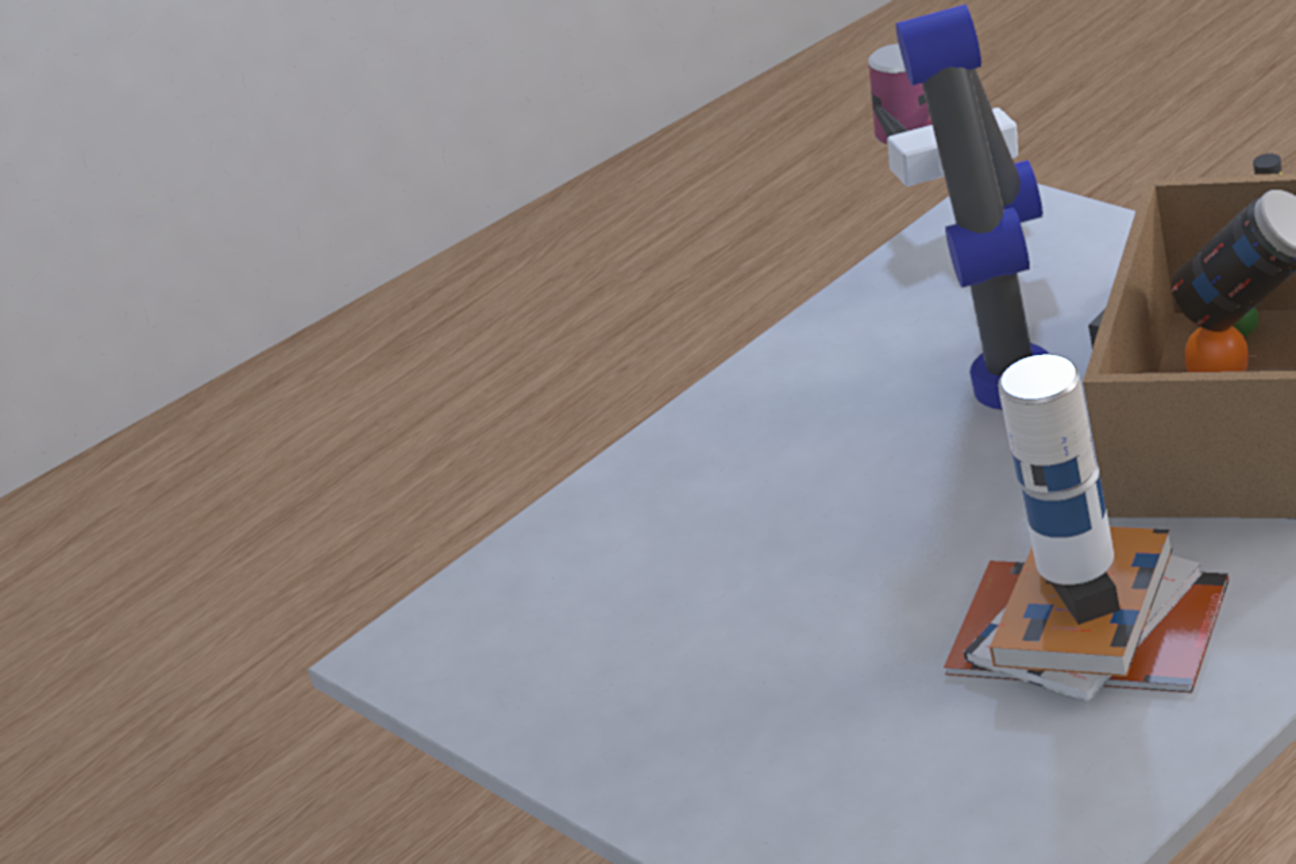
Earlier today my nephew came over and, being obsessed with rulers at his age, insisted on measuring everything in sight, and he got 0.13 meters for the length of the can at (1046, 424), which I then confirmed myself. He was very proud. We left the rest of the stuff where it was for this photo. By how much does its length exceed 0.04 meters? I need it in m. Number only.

0.09

